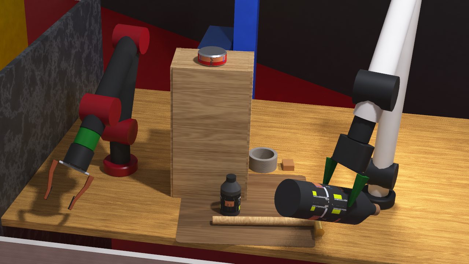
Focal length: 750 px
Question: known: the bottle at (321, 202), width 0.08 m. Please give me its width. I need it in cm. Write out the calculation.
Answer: Real span ≈ 8.0 cm, as given
No estimate is needed, so the answer is 8.0 cm.
